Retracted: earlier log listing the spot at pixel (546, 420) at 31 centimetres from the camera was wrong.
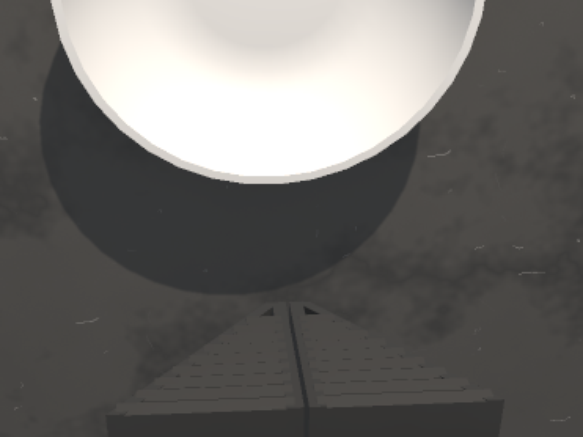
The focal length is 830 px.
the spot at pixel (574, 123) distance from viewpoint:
32 centimetres
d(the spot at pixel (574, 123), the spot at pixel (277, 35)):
12.2 centimetres
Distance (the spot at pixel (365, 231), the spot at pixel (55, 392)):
15.1 centimetres
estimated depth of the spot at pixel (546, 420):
39.8 centimetres
